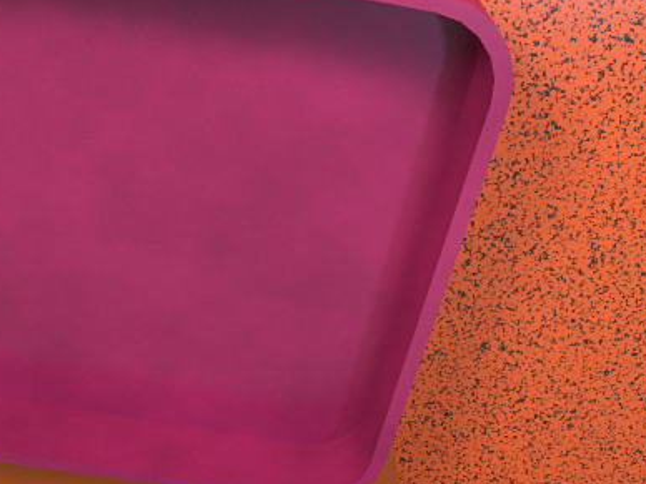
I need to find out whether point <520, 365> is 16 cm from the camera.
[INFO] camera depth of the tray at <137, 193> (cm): 33.5
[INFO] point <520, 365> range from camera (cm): 38.9
